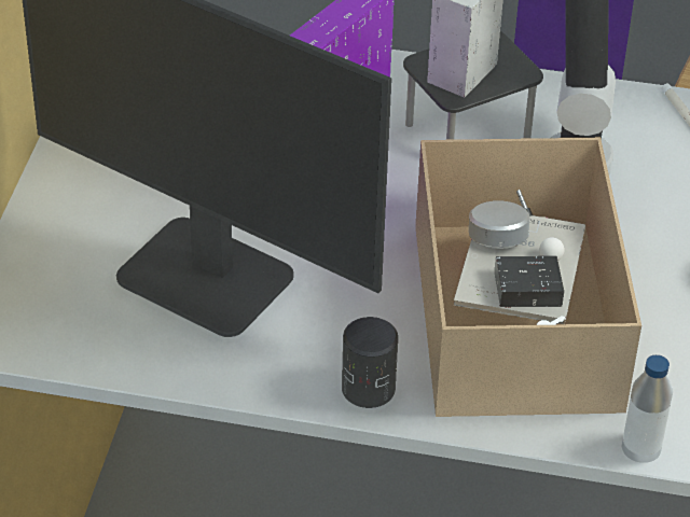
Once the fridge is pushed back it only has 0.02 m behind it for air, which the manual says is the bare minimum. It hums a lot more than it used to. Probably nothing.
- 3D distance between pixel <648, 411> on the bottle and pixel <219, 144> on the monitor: 0.67 m
